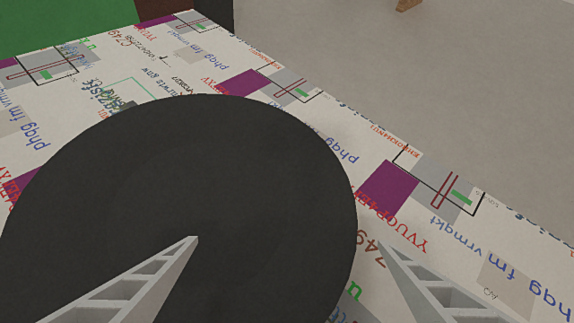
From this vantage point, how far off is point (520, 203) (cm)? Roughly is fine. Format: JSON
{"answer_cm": 108}
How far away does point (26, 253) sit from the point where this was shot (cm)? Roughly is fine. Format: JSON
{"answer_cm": 15}
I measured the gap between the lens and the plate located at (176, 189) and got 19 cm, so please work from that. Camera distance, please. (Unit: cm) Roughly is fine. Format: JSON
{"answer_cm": 19}
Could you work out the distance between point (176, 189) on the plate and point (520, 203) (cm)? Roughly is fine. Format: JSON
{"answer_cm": 135}
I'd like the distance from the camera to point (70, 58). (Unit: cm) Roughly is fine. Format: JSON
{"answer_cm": 28}
